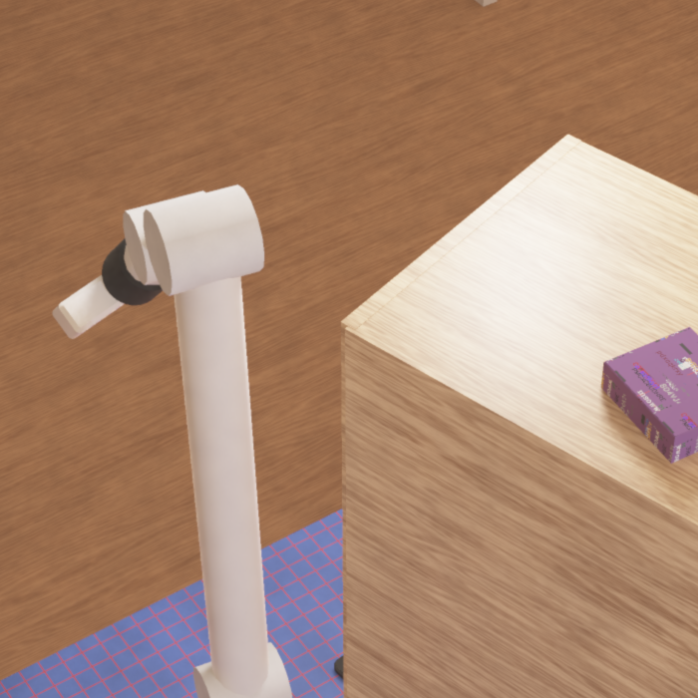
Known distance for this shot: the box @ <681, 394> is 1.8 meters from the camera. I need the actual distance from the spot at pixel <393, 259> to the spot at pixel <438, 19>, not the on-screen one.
I get 1.01 meters.
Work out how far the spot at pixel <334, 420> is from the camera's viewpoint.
The depth is 4.27 meters.
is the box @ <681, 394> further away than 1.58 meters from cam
yes
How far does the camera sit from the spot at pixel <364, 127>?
5.02 meters from the camera.
